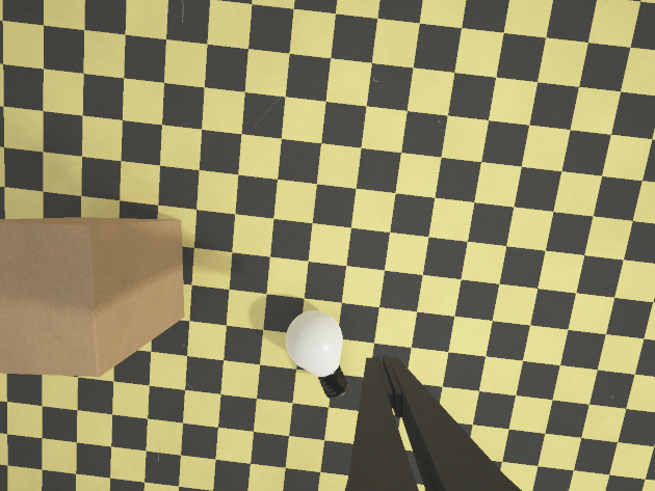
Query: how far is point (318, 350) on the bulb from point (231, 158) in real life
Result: Straight line: 138 millimetres.
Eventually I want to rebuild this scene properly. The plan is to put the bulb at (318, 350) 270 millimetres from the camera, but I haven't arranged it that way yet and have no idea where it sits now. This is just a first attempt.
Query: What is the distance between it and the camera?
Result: Approximately 173 millimetres.
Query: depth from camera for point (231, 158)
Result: The camera is 197 millimetres from point (231, 158).
